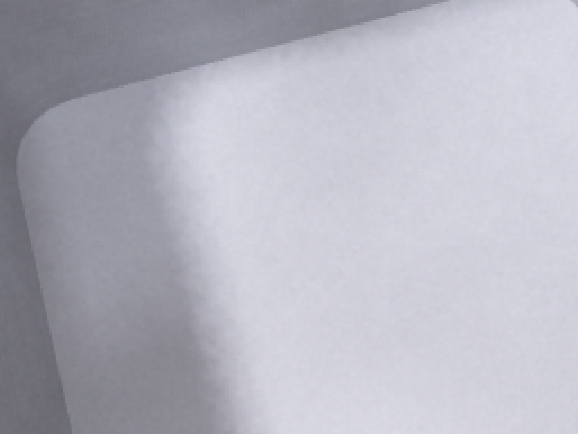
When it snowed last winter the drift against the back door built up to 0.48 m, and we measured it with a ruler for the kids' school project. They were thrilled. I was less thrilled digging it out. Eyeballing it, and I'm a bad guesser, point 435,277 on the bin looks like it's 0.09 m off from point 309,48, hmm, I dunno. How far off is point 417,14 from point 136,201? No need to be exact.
About 0.08 m.
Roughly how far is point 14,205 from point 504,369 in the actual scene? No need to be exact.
About 0.11 m.
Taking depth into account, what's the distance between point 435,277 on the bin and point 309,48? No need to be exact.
About 0.06 m.
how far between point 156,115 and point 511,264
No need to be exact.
About 0.09 m.
